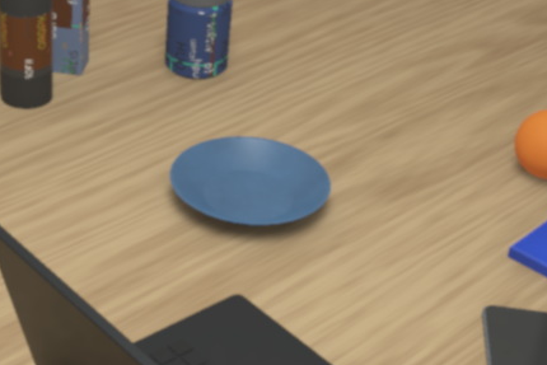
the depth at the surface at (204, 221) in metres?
1.206 metres.
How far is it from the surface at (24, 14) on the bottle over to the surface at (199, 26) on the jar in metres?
0.213 metres.
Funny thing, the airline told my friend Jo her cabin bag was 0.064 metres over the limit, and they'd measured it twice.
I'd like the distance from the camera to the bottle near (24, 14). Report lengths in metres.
1.295 metres.
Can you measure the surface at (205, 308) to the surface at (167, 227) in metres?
0.143 metres.
